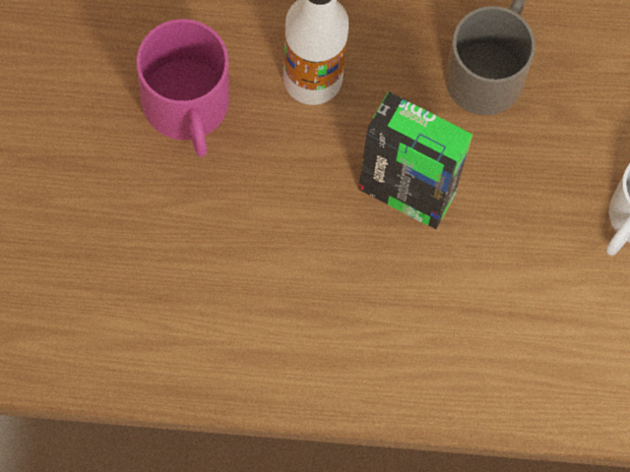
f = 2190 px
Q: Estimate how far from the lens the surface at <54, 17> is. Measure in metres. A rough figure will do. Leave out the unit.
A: 2.2
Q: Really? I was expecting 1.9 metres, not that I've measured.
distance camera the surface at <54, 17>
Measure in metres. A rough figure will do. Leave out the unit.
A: 2.2
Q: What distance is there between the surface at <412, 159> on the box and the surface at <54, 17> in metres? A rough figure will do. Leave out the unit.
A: 0.4
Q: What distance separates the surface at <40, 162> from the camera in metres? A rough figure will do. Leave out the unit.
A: 2.2
